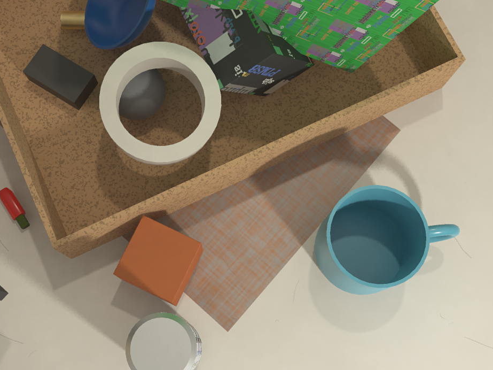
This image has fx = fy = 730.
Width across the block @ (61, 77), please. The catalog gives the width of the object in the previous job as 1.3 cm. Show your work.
Depth ≈ 70.6 cm
Edge pixels: (50, 92), (70, 60)
Size in the image = sqrt((70 - 50)^2 + (92 - 60)^2) = 38 px
Real size = depth * size in the image / focal length = 70.6 * 38 / 730 = 3.7 cm
